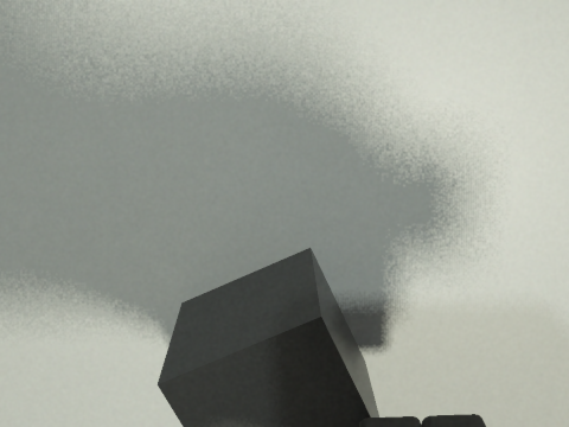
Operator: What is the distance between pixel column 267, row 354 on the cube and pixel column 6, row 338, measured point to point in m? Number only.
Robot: 0.069
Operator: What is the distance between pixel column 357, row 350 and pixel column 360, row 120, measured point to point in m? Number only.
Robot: 0.051
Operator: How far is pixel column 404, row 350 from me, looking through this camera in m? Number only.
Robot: 0.145
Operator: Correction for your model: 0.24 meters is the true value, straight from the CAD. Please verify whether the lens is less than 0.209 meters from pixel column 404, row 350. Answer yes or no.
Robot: No.
